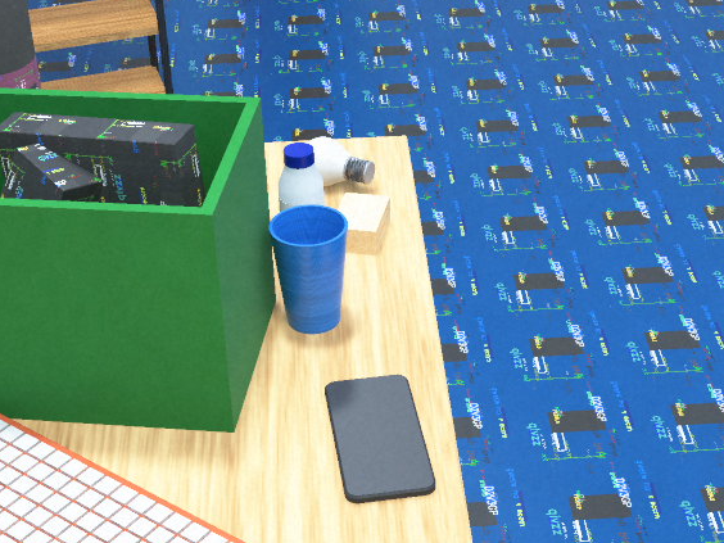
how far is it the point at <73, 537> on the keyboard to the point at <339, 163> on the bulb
approximately 57.7 cm
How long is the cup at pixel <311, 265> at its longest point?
approximately 12 cm
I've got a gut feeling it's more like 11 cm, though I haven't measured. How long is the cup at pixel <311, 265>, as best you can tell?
approximately 12 cm
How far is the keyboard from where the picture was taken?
approximately 114.7 cm
